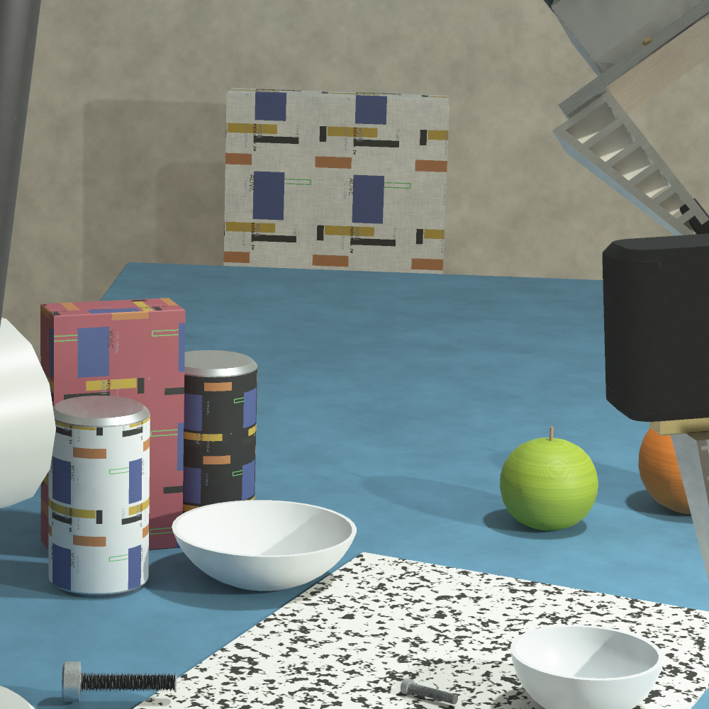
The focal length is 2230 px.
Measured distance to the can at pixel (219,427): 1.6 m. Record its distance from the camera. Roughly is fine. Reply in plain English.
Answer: The can at pixel (219,427) has a depth from the camera of 1.6 m.
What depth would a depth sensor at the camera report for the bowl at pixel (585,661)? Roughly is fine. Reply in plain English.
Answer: Seen from the camera, the bowl at pixel (585,661) lies at a depth of 1.3 m.
